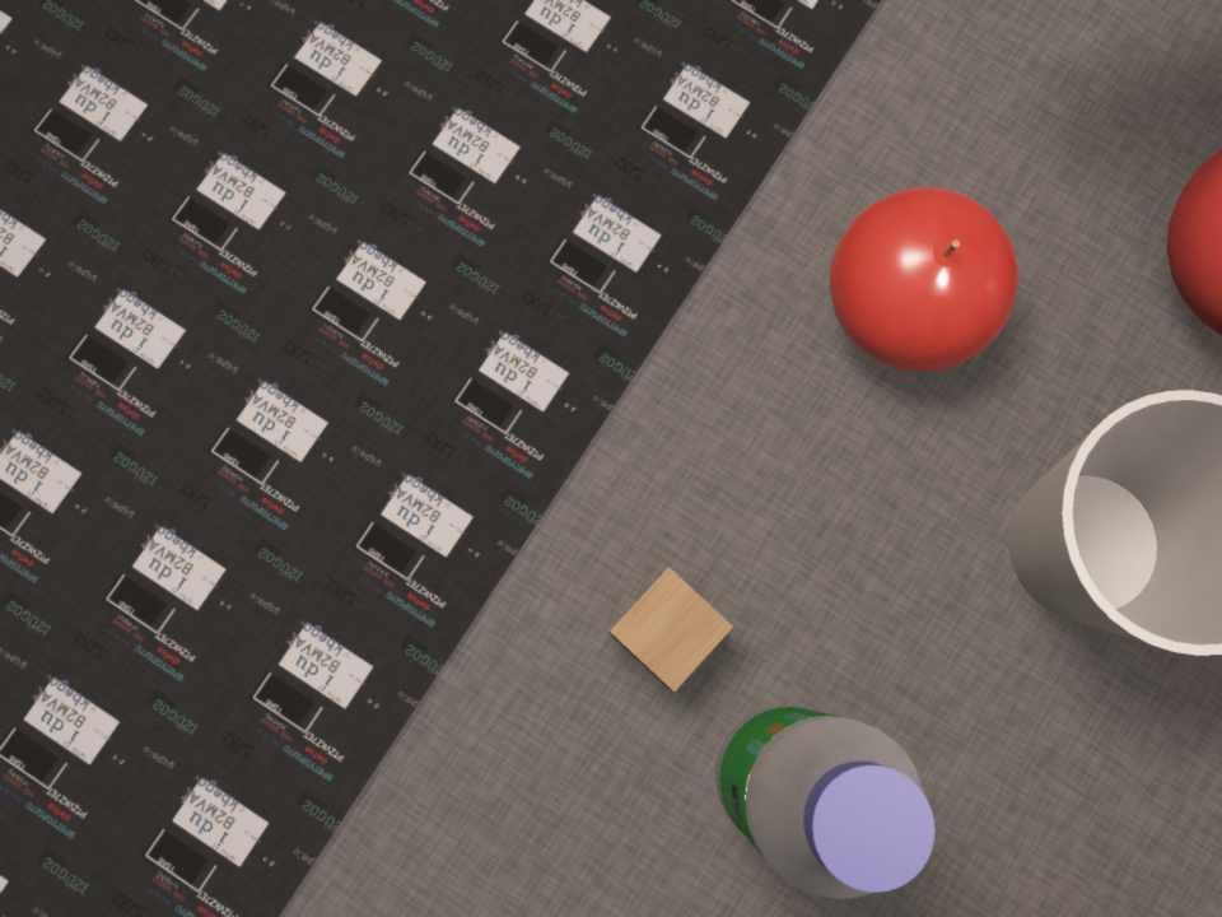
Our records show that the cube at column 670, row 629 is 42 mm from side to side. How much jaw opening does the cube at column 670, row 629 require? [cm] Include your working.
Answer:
True size ≈ 4.2 cm (given)
No estimate is needed, so the answer is 4.2 cm.
